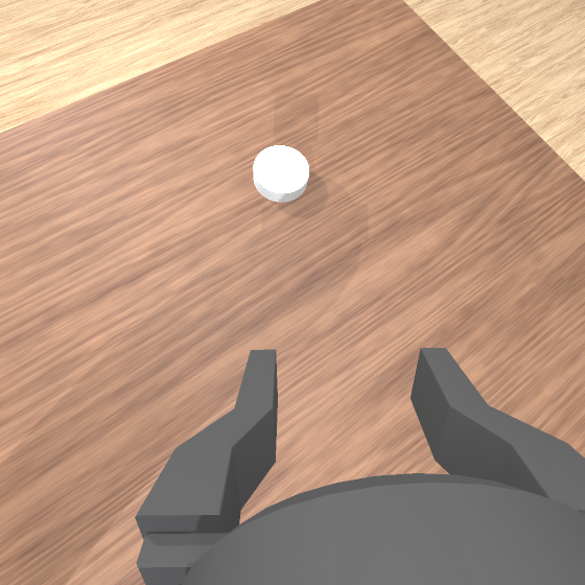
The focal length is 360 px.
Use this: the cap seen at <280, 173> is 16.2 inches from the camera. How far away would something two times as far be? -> Going by the figure you gave, it's 32.4 inches.
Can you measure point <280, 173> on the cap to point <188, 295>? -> From point <280, 173> on the cap to point <188, 295> it is 6.7 inches.
